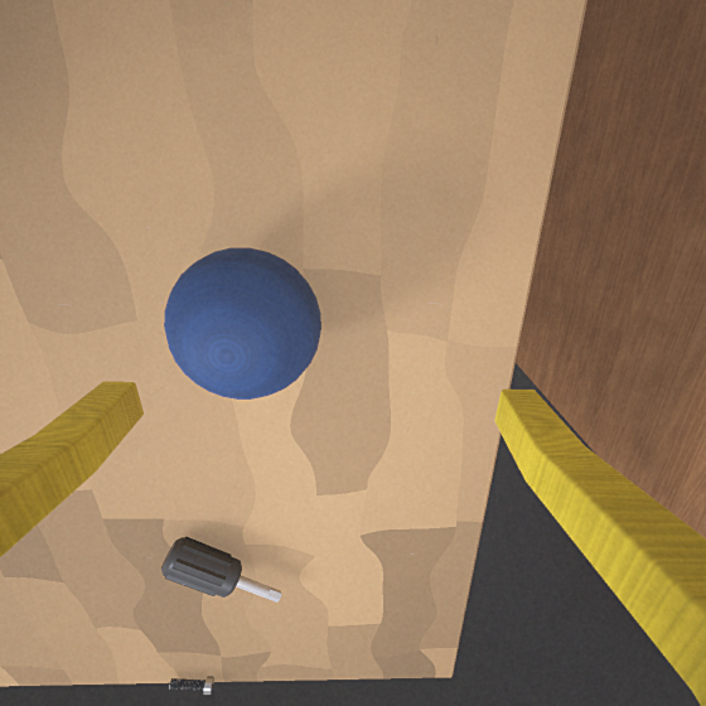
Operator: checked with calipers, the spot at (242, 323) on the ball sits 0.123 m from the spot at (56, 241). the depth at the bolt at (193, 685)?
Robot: 0.347 m from the camera.
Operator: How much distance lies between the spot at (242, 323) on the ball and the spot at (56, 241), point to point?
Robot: From what you told me, 0.123 m.
